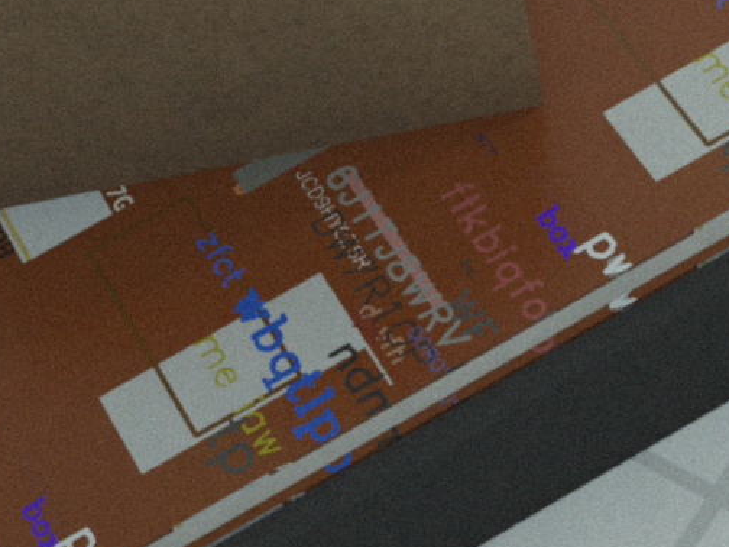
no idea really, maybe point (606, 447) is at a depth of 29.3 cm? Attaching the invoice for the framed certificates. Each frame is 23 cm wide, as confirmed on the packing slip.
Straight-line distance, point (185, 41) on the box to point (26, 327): 4.5 cm.
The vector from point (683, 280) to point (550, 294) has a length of 2 cm.
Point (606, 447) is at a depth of 33.3 cm.
